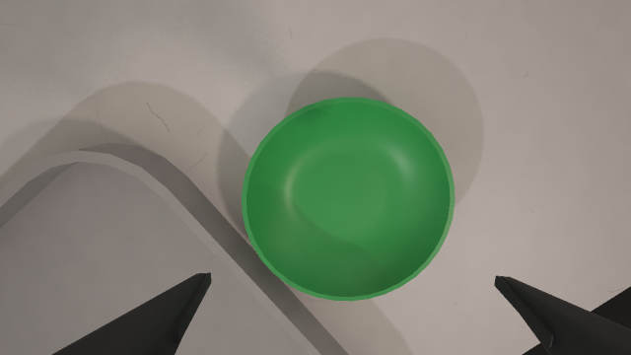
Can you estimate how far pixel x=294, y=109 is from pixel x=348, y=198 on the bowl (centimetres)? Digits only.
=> 6.9
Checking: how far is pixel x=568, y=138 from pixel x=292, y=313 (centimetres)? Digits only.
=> 21.7
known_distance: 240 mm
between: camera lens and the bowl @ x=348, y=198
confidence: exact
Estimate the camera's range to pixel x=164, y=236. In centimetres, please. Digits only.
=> 24.8
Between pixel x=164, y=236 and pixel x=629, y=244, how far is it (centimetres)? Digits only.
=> 33.7
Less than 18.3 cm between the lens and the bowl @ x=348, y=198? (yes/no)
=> No.
